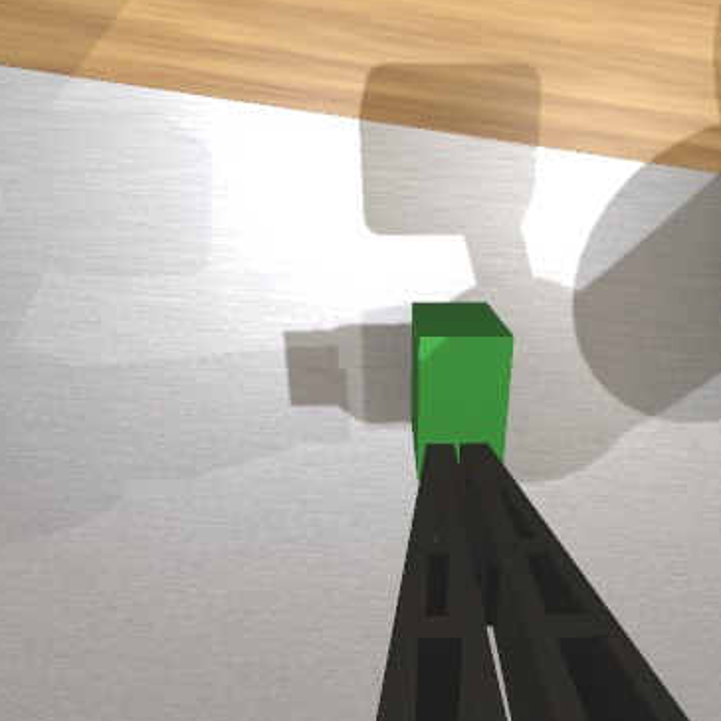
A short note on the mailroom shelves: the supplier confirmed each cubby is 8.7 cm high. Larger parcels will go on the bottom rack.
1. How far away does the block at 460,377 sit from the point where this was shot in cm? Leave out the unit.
11.5
